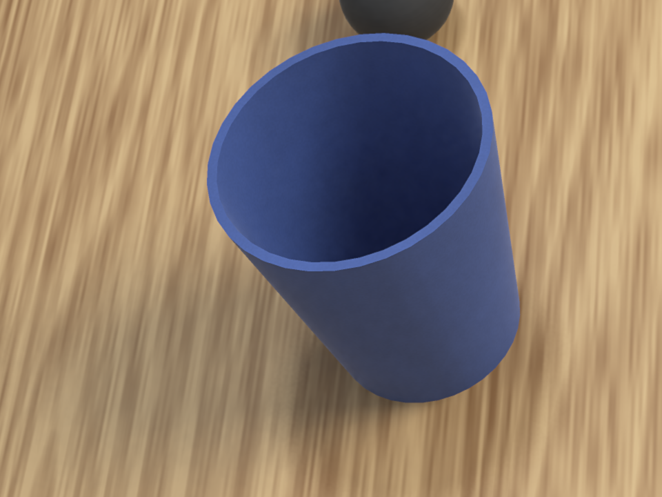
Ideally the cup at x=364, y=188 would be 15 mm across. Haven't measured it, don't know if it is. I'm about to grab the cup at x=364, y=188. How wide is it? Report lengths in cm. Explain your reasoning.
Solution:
Depth ≈ 62.4 cm
Opposite edges: (287, 302), (493, 120)
Size in pixels = √((493 - 287)² + (302 - 120)²) = 275 px
Focal length ≈ 2210 px
Actual size = depth × size in pixels / focal length = 62.4 × 275 / 2210 = 7.8 cm
